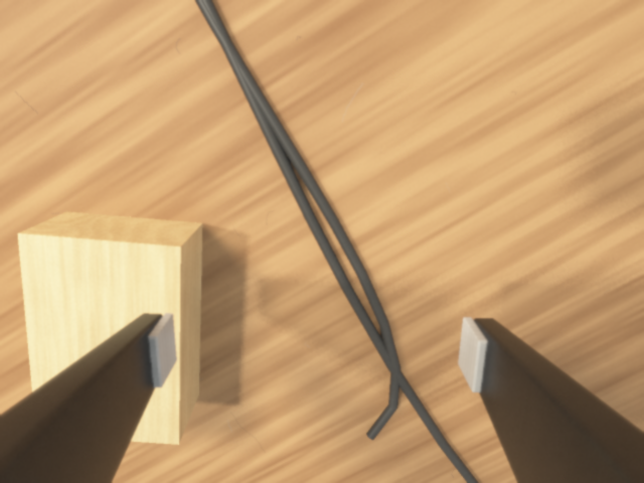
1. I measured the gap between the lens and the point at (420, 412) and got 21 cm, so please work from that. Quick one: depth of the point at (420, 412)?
21 cm
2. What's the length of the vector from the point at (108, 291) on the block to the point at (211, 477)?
11 cm
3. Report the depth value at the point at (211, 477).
22 cm
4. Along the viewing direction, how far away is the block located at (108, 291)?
16 cm
